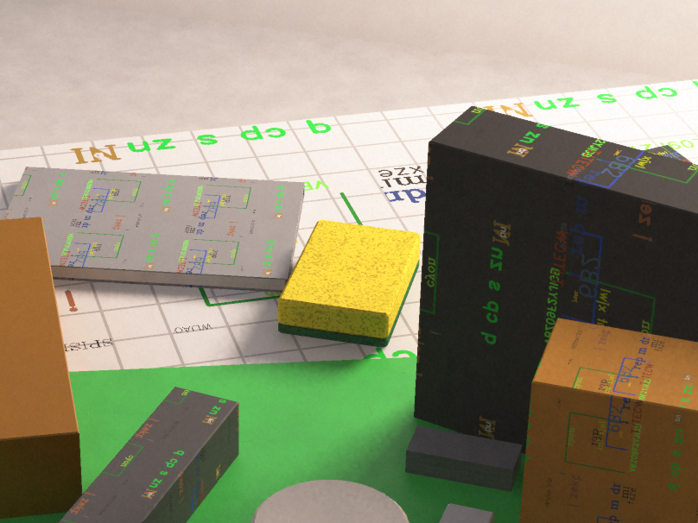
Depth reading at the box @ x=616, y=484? 41.8 in
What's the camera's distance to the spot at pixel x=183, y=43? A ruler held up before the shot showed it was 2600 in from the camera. Roughly 150.6 in. The 2600 in figure must have the wrong number or unit.
